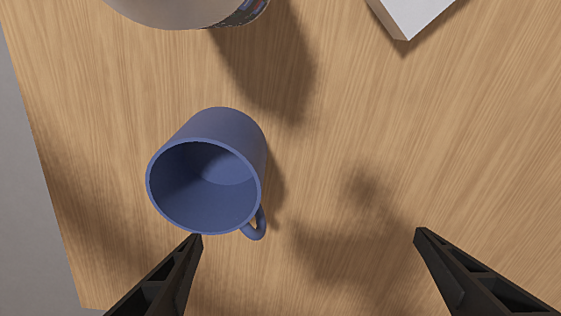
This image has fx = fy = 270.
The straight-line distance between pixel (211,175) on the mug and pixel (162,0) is 8.2 inches.
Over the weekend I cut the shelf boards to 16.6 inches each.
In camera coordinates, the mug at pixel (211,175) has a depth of 10.9 inches.
